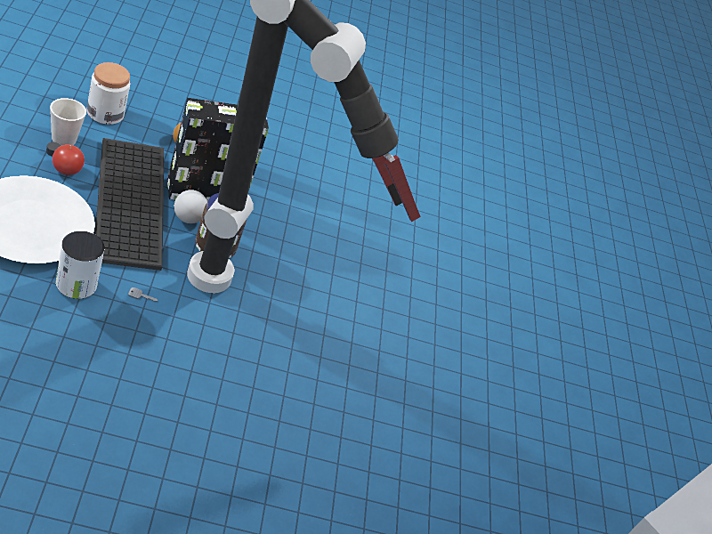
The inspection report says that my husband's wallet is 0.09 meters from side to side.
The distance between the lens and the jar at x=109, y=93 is 2.12 meters.
